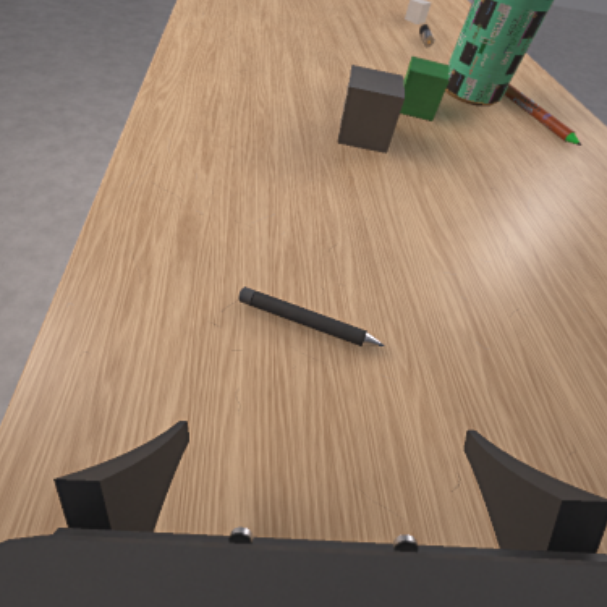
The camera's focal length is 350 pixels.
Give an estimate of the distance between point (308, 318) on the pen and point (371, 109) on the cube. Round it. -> about 21cm
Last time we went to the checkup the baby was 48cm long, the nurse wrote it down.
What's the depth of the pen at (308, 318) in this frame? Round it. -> about 19cm
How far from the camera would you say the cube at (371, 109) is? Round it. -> about 30cm
